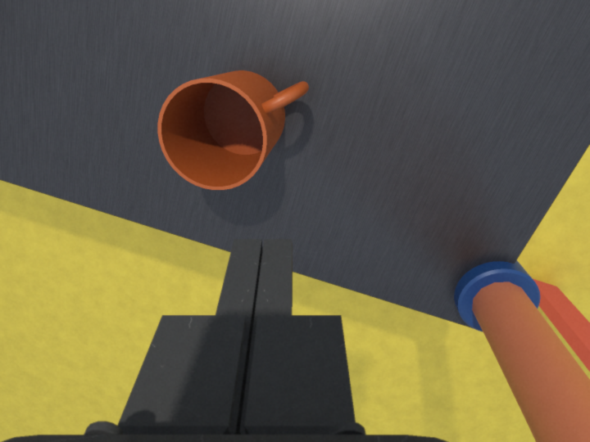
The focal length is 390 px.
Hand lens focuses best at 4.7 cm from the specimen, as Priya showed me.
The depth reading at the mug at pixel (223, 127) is 41.9 cm.
